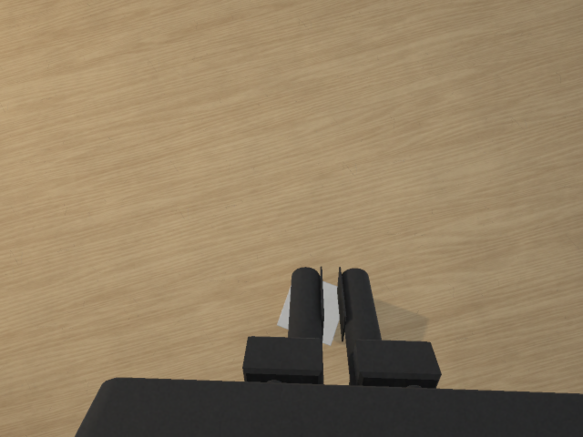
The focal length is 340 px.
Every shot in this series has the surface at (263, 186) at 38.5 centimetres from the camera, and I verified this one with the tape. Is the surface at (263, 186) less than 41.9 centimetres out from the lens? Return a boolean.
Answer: True
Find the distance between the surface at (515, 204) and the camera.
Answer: 36.4 centimetres
